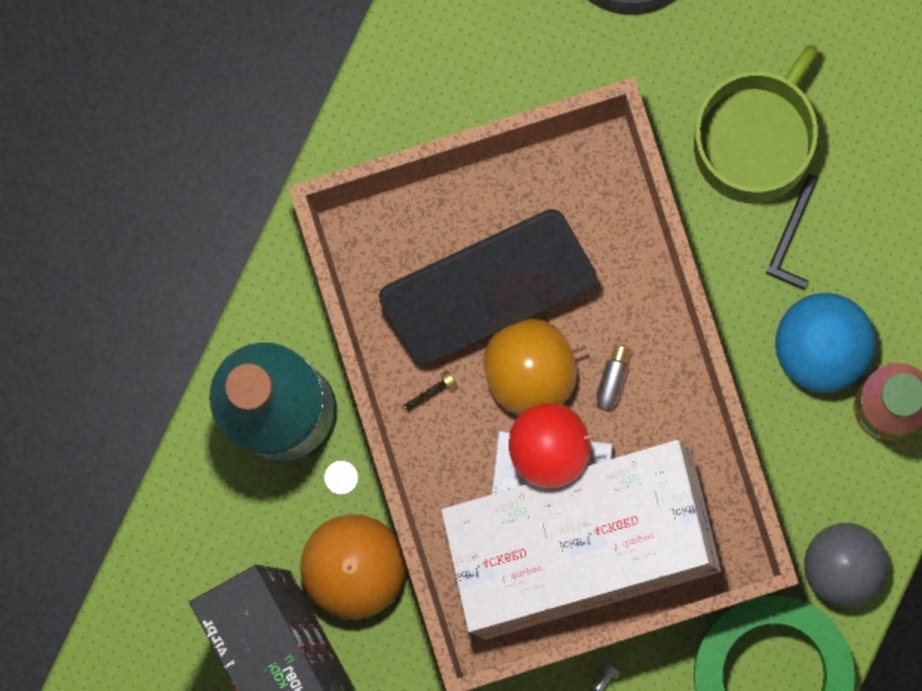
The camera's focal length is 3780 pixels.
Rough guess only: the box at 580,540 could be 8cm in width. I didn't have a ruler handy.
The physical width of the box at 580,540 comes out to 9cm.
